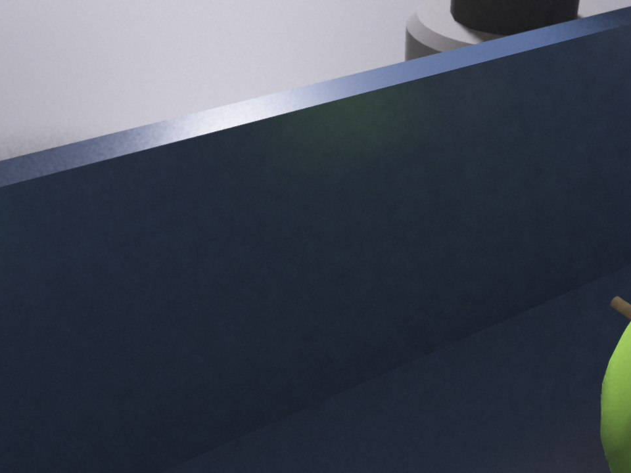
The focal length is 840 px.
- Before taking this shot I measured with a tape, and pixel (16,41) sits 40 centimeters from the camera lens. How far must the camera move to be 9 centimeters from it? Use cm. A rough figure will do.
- 31 centimeters
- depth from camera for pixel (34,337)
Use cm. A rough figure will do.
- about 15 centimeters
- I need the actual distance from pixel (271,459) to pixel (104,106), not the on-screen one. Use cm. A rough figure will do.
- about 20 centimeters
